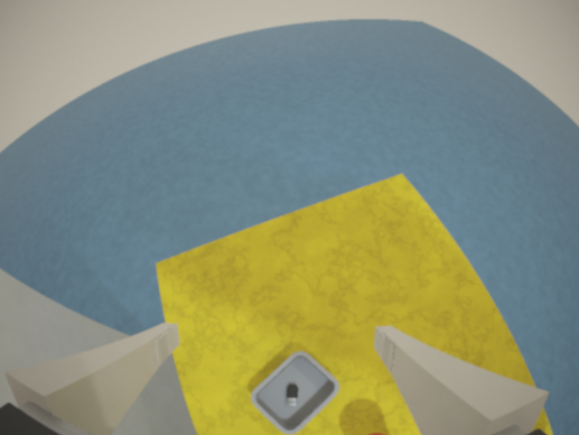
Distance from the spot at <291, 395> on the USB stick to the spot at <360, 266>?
Roughly 233 millimeters.
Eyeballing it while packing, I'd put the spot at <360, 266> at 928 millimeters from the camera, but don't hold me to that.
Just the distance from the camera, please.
Roughly 431 millimeters.
